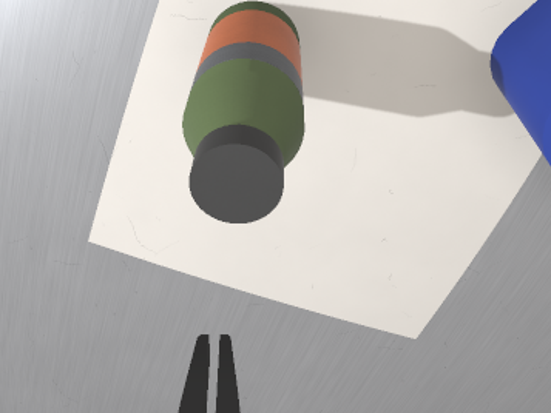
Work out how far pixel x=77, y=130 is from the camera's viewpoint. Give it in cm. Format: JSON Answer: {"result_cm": 33.7}
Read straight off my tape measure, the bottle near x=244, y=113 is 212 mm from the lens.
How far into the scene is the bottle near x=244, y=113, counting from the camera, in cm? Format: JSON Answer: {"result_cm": 21.2}
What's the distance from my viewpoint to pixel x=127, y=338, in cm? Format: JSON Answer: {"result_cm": 42.8}
